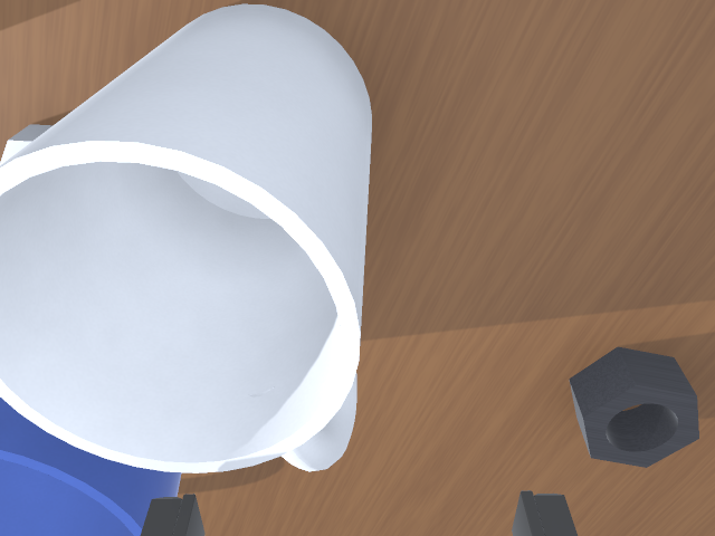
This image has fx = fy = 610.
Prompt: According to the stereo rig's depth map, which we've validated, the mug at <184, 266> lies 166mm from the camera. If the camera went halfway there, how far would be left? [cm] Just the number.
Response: 8.3

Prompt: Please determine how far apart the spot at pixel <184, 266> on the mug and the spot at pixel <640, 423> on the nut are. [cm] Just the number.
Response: 18.2

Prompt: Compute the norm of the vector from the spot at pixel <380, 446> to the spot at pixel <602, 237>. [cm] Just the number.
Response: 12.6

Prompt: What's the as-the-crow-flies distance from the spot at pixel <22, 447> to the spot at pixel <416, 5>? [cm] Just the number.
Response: 14.3

